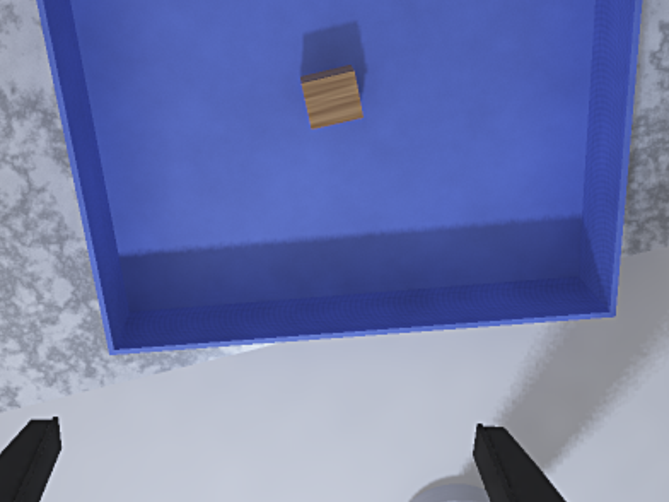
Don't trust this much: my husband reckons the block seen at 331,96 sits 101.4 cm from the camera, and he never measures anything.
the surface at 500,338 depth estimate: 53.1 cm.
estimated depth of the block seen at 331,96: 42.5 cm.
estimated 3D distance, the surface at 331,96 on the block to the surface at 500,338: 22.1 cm.
